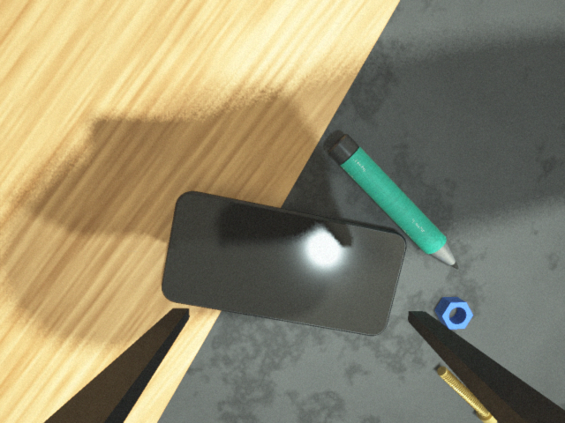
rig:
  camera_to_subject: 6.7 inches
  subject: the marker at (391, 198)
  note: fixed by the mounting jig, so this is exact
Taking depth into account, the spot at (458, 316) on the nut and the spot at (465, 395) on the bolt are 1.9 inches apart.
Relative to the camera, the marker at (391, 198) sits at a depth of 6.7 inches.
